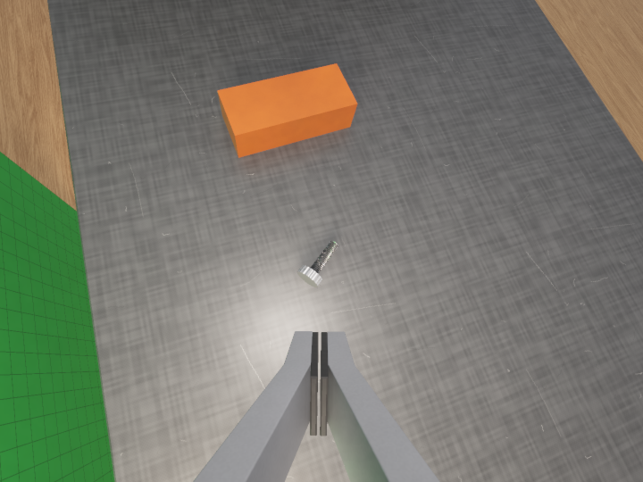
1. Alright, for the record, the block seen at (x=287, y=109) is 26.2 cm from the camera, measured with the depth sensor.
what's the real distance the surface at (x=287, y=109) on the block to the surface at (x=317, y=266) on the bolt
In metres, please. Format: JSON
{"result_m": 0.119}
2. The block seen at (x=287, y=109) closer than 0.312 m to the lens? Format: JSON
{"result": true}
